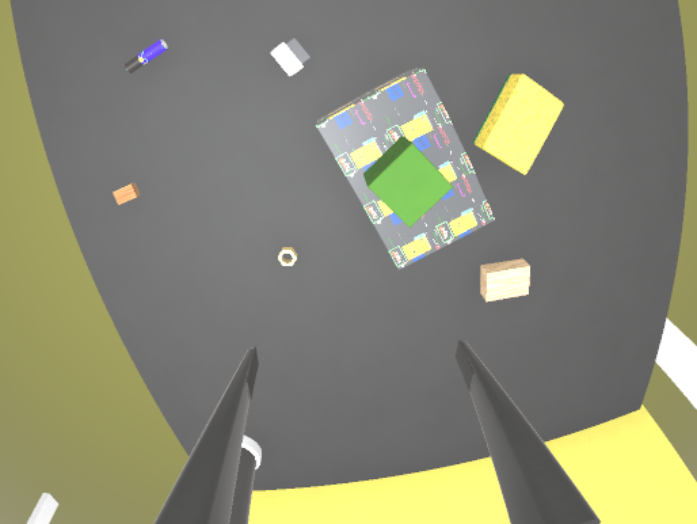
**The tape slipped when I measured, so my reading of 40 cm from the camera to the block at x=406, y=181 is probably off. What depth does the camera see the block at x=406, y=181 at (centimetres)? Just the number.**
32.1

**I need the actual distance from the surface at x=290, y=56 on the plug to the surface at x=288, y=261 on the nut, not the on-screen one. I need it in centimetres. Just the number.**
23

